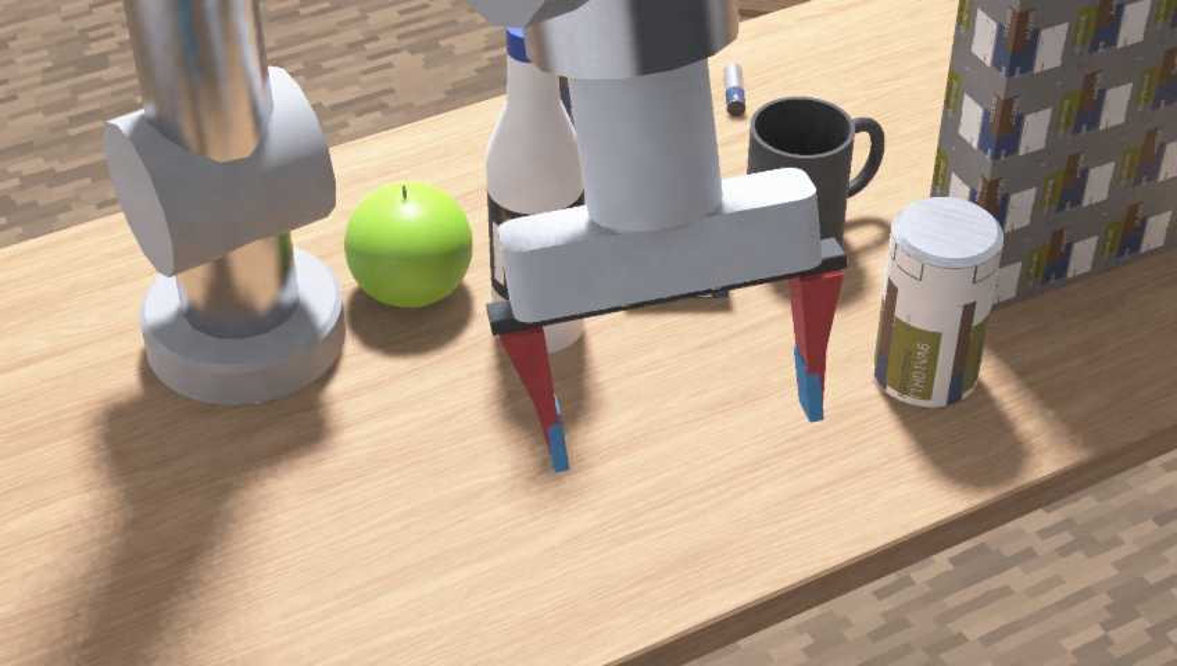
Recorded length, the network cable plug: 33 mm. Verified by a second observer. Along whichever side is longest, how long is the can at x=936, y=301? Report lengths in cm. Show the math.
Distance from the camera ≈ 118.1 cm
Opposite edges: (916, 405), (953, 199)
Size in pixels = √((953 − 916)² + (405 − 199)²) = 209 px
Focal length ≈ 1930 px
Physical size = distance from the camera × size in pixels / focal length = 118.1 × 209 / 1930 = 12.8 cm
